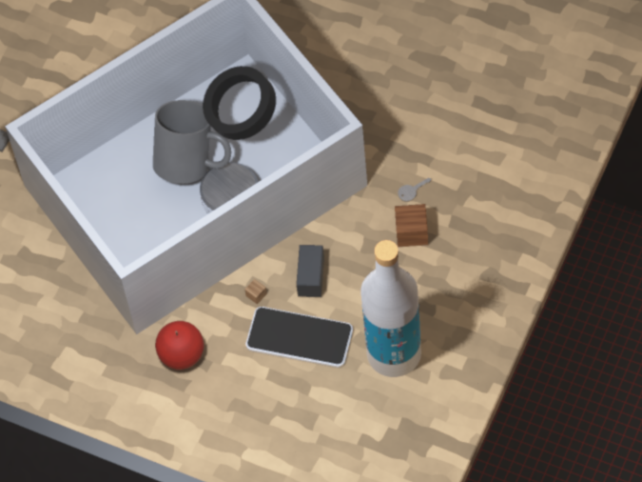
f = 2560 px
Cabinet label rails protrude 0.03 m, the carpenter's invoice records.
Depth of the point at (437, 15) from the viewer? around 3.83 m
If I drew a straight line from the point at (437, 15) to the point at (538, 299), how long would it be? around 0.5 m
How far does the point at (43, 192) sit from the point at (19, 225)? around 0.1 m
